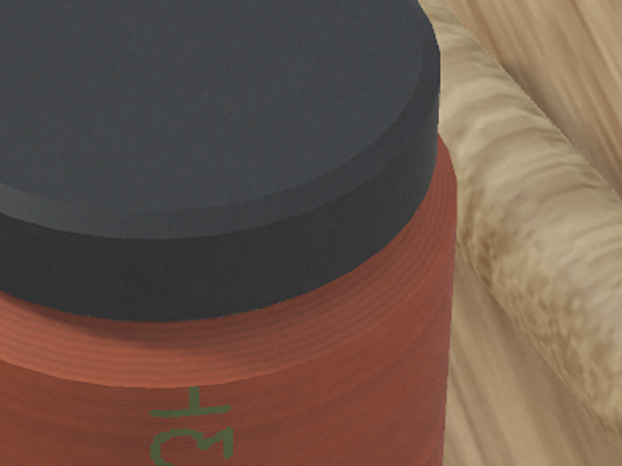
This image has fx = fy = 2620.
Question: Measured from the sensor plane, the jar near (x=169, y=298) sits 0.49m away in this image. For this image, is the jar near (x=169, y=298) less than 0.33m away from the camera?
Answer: No

